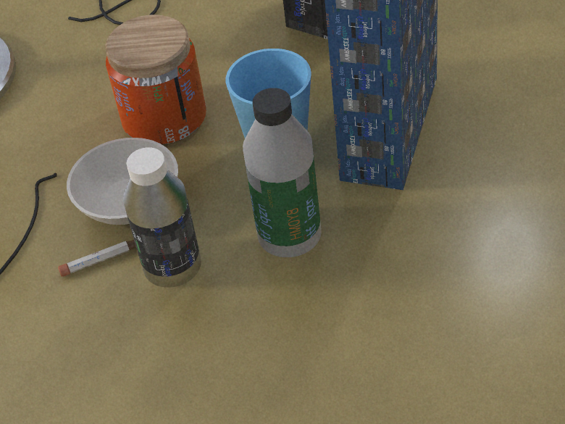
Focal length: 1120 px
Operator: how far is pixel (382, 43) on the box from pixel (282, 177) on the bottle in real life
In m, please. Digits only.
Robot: 0.13
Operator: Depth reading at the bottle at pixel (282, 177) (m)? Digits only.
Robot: 0.9
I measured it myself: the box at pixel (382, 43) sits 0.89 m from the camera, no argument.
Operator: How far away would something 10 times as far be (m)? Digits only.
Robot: 8.9
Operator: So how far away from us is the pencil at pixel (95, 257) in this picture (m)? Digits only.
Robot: 0.98
